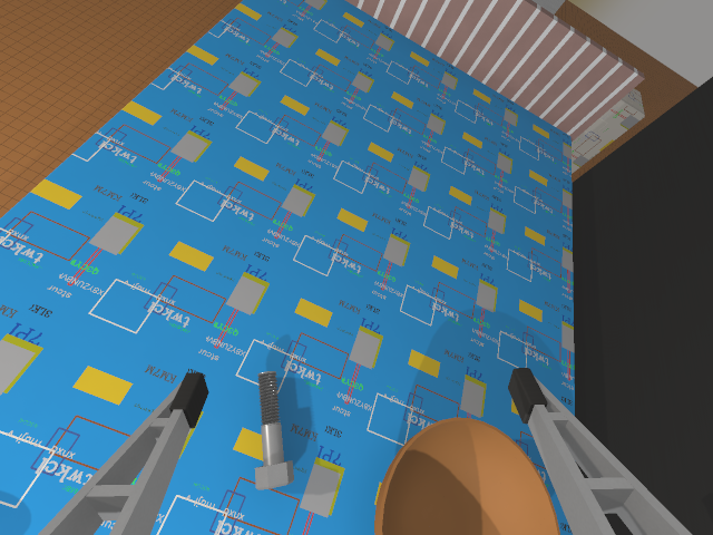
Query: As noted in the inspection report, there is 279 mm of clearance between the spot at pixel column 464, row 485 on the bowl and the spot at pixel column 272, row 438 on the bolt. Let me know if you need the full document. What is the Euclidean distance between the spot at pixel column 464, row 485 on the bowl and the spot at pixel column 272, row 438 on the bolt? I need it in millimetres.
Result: 279 mm.
